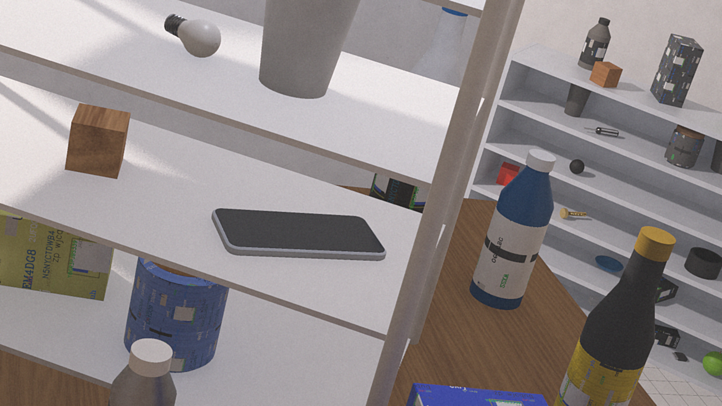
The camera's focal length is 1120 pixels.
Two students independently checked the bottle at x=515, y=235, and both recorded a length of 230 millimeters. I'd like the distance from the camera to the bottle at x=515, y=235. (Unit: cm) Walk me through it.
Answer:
Physical size = 23.0 cm, as given
Edges: (491, 307), (543, 150)
Size in pixels = √((543 - 491)² + (307 - 150)²) = 165 px
Distance = focal length · physical size / size in pixels = 1120 · 23.0 / 165 = 156.1 cm
